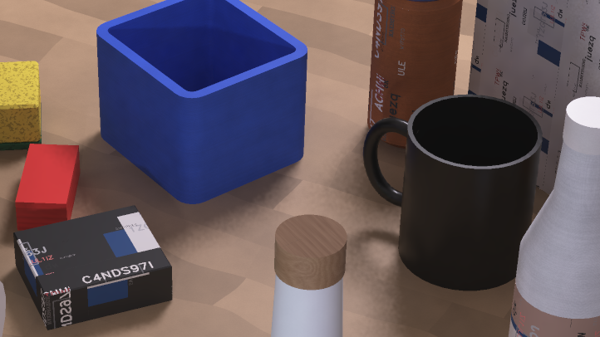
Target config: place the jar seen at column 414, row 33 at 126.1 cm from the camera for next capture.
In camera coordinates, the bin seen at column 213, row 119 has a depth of 127.1 cm.
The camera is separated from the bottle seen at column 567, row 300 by 101.5 cm.
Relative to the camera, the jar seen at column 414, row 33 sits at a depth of 129.3 cm.
